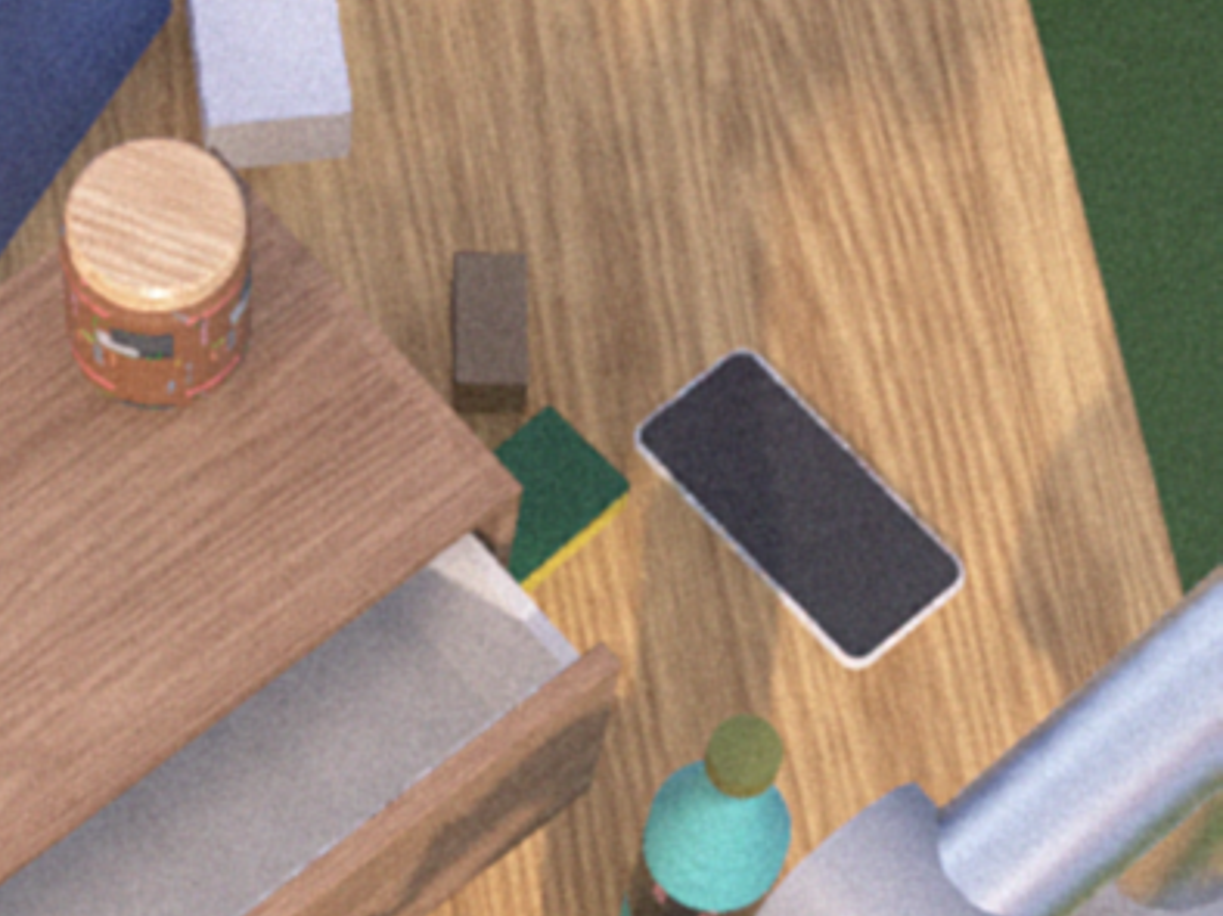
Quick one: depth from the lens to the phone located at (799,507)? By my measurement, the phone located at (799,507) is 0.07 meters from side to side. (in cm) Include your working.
Real size ≈ 7.0 cm (given)
Edges: (744, 560), (852, 453)
Apparent size = √((852 - 744)² + (560 - 453)²) = 152 px
Focal length ≈ 4200 px
Depth = focal length × real size / apparent size = 4200 × 7.0 / 152 = 193.4 cm
